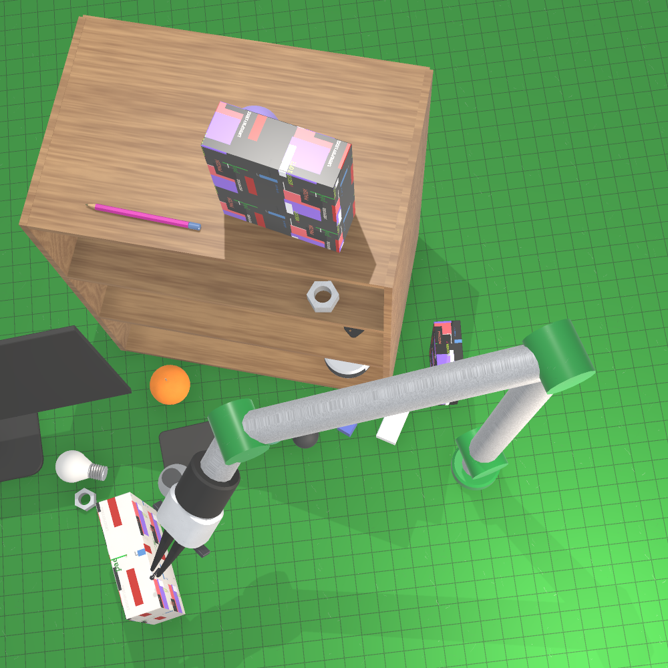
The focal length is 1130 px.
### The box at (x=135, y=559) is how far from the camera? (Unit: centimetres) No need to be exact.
165 cm

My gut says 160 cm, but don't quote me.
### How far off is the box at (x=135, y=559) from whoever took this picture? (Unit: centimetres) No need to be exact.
165 cm

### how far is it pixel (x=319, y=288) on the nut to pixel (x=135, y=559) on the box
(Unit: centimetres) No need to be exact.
49 cm

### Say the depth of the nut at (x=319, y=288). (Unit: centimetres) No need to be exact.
156 cm

